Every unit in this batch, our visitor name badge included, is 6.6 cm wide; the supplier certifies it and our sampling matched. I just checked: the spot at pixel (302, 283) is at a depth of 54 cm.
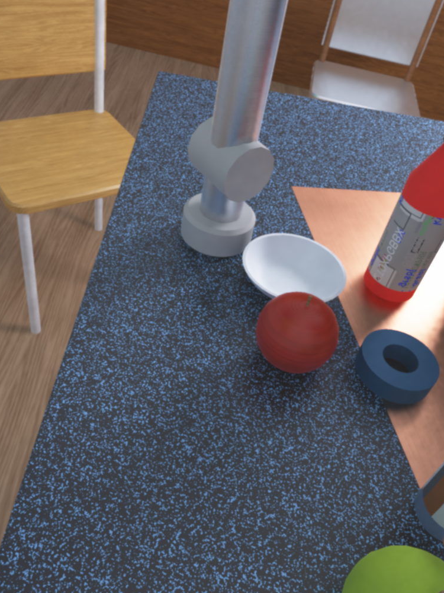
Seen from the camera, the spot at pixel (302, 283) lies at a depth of 54 cm.
